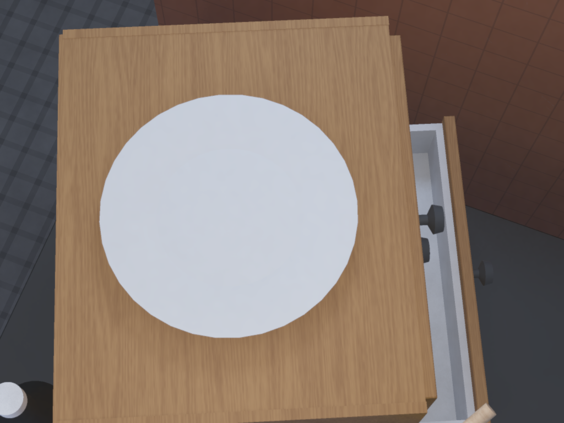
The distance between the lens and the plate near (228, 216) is 94.3 cm.
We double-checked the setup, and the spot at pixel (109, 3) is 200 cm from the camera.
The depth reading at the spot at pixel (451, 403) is 109.4 cm.
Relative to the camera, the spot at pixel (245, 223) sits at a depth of 87.4 cm.
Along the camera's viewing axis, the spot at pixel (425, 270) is 114.1 cm out.
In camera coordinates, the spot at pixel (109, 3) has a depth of 200 cm.
